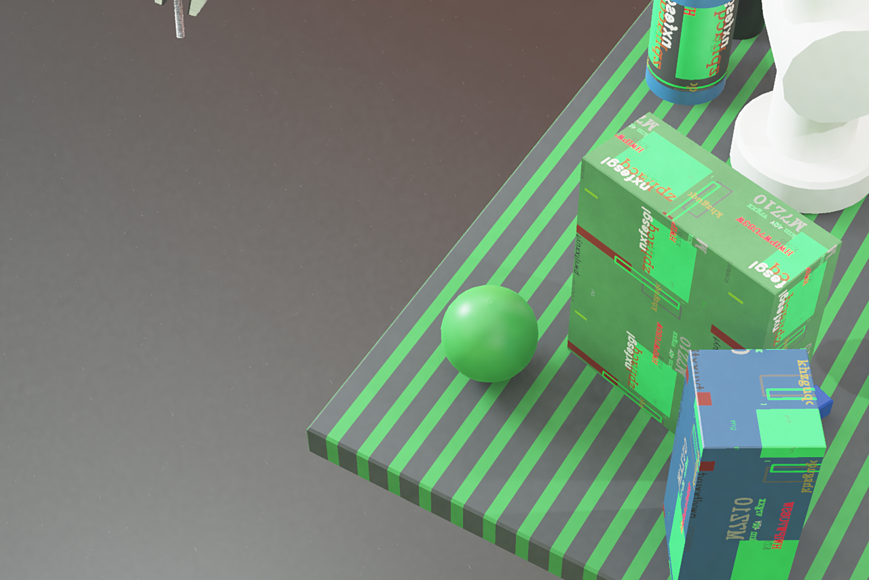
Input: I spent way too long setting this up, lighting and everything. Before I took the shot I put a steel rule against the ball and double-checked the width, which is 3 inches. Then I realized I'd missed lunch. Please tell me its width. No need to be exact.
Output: 3 inches
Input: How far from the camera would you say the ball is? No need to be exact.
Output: 49 inches
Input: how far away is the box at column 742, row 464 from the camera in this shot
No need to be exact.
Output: 41 inches
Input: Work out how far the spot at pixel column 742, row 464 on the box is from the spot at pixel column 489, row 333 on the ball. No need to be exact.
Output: 11 inches
